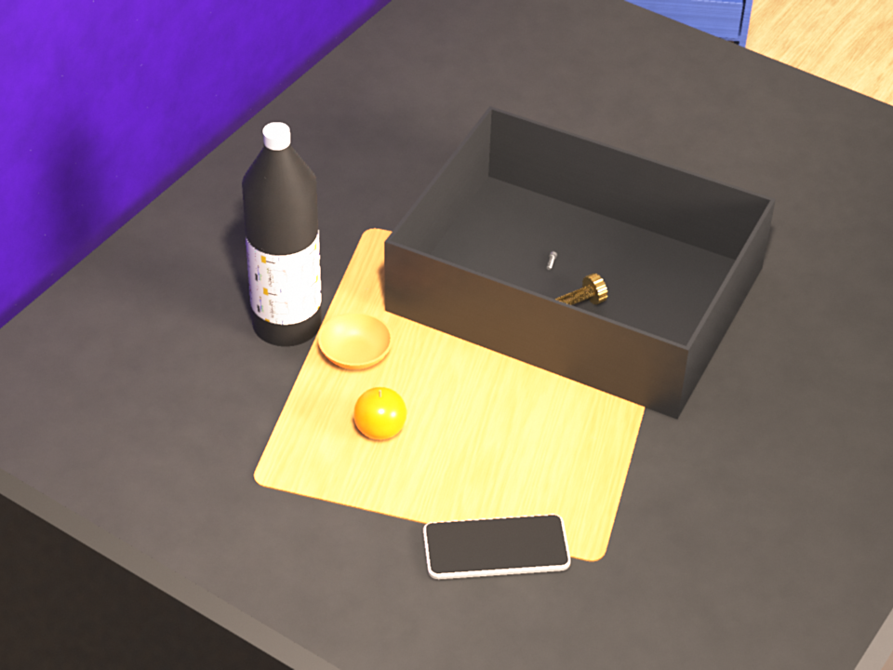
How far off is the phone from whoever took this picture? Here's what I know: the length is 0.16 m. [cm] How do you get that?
Actual size ≈ 16.0 cm (as stated)
Edges: (426, 551), (566, 541)
Apparent size = √((566 - 426)² + (551 - 541)²) = 140 px
Focal length ≈ 1890 px
Depth = focal length · actual size / apparent size = 1890 · 16.0 / 140 = 216.0 cm
